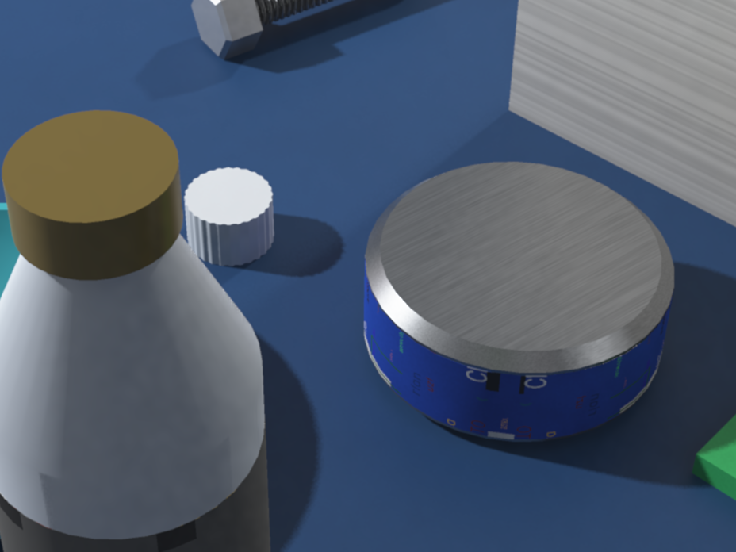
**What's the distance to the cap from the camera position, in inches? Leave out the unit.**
19.4

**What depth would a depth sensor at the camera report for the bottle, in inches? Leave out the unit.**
11.2

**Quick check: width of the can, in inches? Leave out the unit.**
3.2

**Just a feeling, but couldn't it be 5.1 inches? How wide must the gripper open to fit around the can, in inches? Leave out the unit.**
3.2

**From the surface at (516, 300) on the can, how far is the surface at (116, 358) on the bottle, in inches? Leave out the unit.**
7

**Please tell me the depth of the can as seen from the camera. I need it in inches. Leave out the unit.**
17.2

